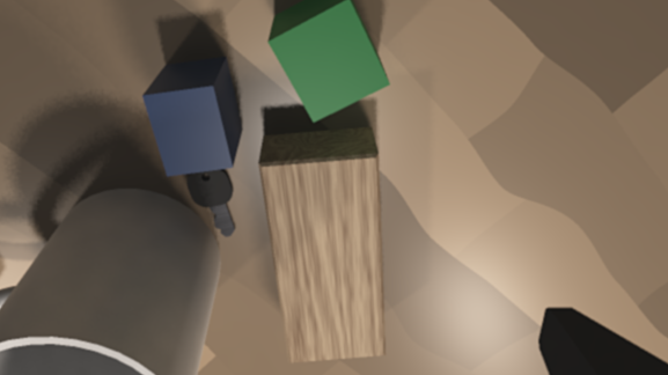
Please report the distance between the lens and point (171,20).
9 inches.
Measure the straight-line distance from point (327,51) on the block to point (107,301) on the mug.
4.6 inches.
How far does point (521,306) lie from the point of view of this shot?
12.2 inches.
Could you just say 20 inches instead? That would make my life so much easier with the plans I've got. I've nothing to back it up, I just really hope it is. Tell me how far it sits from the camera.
12.2 inches.
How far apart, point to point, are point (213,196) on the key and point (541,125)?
6.1 inches.
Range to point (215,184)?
10.3 inches.
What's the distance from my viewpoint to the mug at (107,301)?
7.8 inches.
